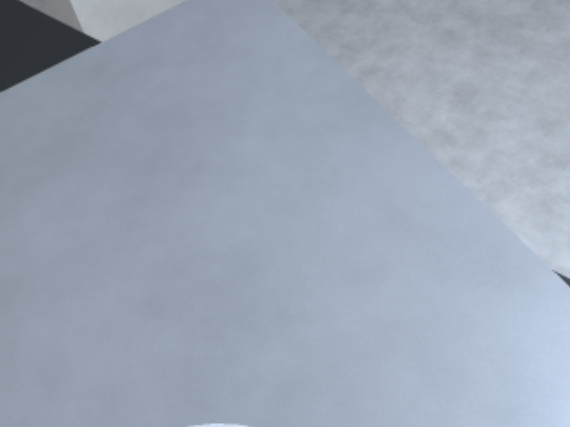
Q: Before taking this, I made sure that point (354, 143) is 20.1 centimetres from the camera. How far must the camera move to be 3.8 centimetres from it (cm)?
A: 16.3
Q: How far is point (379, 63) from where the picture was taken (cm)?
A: 118.8
